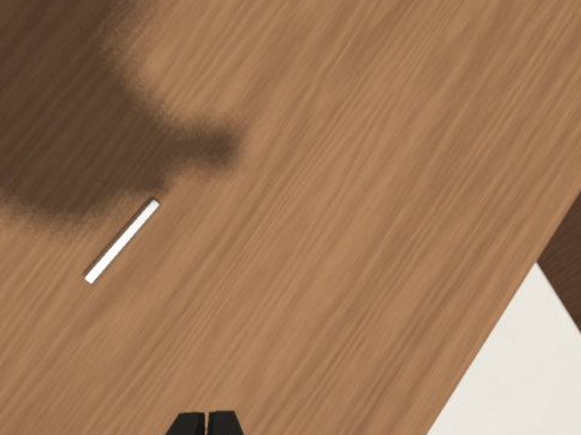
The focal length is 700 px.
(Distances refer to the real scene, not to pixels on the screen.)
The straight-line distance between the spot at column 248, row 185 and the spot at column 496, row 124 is 13.6 centimeters.
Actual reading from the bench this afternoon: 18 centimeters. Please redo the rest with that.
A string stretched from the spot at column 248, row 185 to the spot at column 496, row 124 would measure 18 centimeters.
